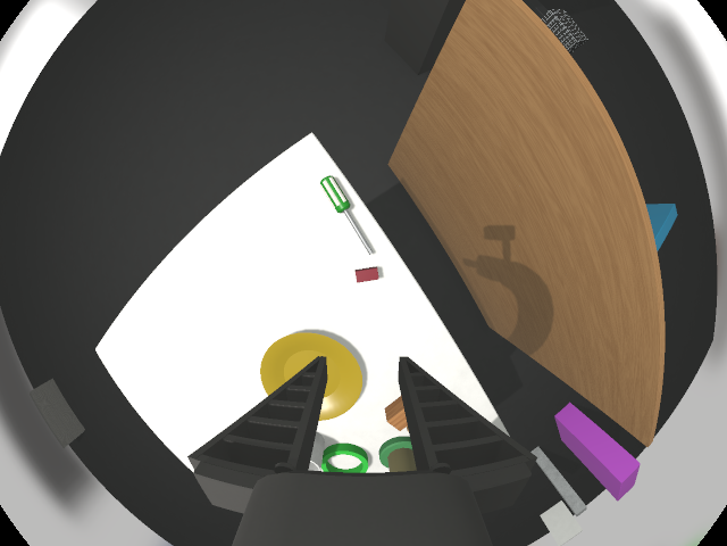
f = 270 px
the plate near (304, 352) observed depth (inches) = 17
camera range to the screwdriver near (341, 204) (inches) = 15
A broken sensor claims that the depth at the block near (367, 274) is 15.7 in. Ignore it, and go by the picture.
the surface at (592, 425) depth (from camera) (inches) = 42.9
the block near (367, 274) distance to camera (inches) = 15.8
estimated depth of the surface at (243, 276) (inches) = 16.4
